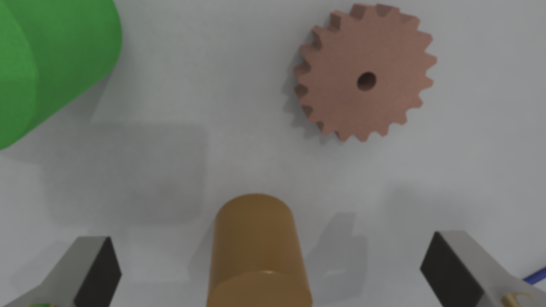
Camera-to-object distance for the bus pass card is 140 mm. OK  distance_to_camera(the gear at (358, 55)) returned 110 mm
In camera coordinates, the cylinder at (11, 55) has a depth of 60 mm.
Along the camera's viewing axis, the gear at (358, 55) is 110 mm out.
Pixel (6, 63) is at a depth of 61 mm.
